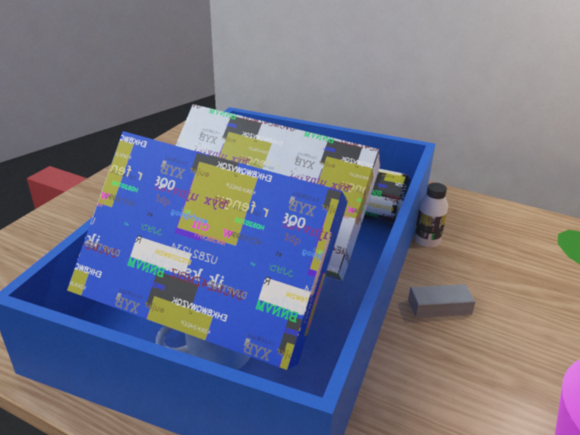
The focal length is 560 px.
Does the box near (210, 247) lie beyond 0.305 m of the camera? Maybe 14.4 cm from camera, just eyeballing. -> yes
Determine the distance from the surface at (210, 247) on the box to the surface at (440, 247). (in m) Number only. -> 0.463
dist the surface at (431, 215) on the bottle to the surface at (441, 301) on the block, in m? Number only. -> 0.165
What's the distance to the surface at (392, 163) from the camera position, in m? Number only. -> 1.011
